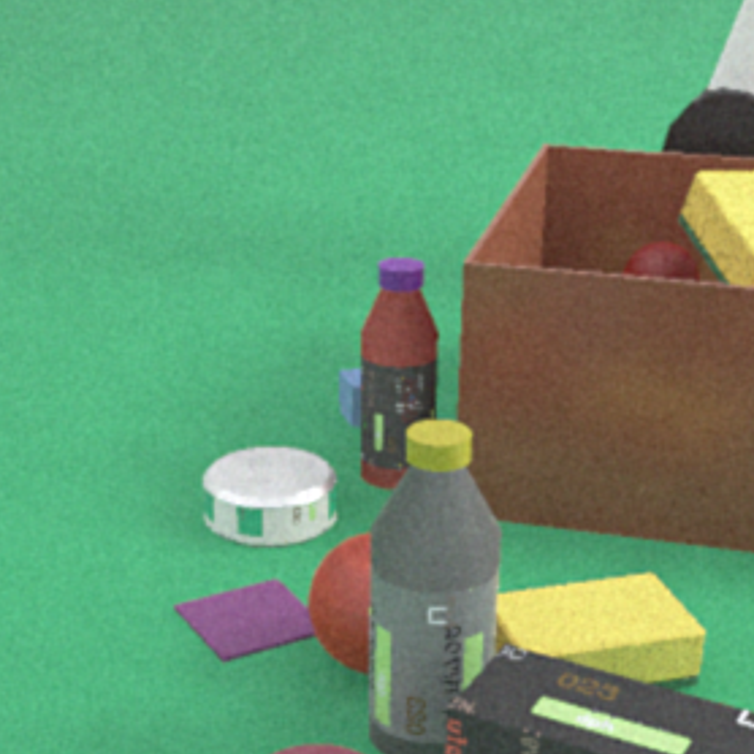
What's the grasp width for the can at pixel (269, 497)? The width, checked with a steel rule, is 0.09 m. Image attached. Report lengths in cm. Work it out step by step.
True size: about 9.0 cm (given)
No estimate is needed, so the answer is 9.0 cm.
